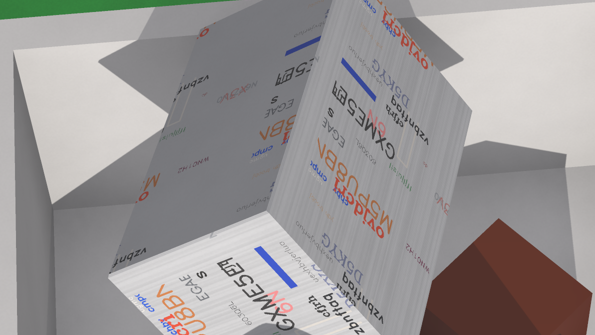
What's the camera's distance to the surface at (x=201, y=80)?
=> 82.9 centimeters
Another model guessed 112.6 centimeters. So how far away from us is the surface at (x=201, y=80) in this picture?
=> 82.9 centimeters
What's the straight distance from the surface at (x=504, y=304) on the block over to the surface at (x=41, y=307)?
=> 17.3 centimeters
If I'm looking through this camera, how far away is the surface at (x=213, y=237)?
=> 74.7 centimeters
